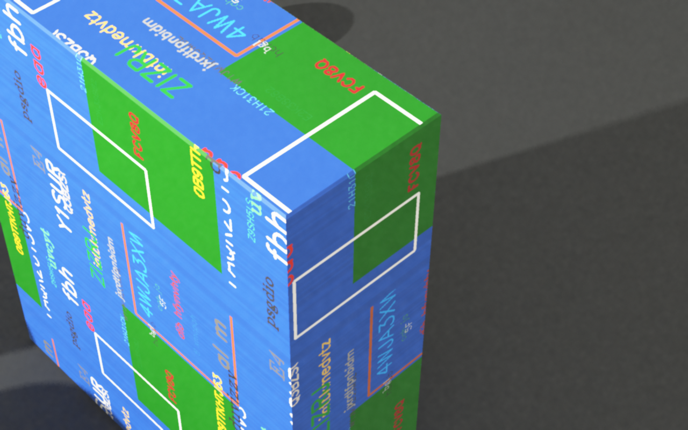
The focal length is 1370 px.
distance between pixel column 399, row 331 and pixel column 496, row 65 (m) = 0.3
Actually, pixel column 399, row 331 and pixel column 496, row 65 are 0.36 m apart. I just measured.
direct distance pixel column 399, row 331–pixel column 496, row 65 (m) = 0.36
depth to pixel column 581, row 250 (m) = 0.74
